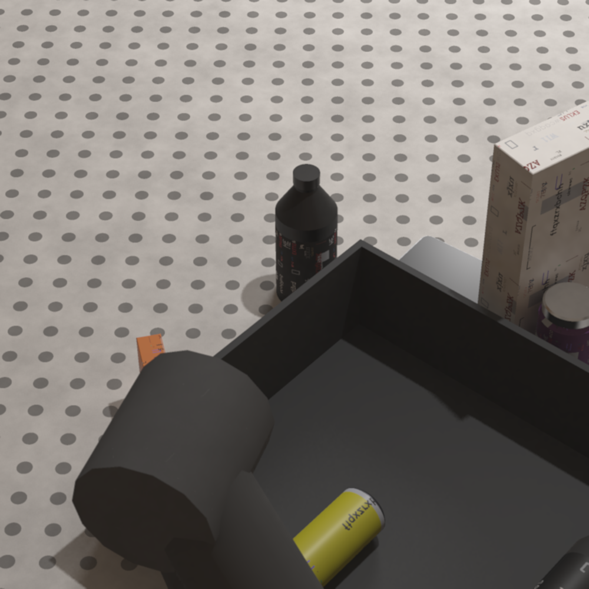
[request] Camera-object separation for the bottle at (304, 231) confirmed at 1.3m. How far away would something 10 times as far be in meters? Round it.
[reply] Going by the figure you gave, it's 13m.
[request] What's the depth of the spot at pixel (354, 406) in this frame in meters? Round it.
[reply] The camera is 1.3m from the spot at pixel (354, 406).
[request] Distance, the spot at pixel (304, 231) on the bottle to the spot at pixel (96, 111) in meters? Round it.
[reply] 0.4m
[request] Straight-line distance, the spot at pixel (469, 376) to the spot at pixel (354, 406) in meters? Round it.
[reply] I get 0.1m.
